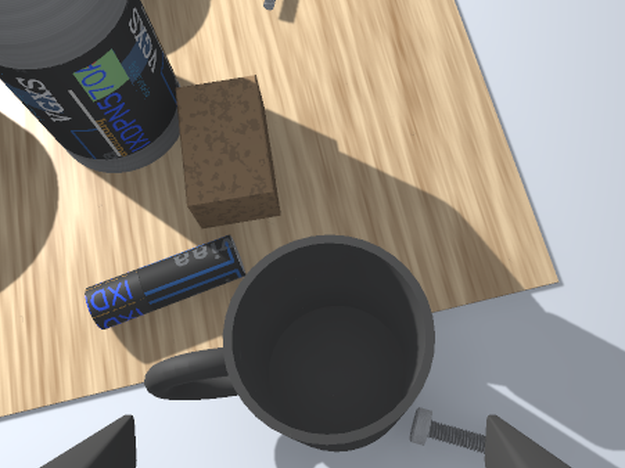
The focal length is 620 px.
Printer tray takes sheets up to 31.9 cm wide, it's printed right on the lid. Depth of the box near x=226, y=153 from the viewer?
About 29 cm
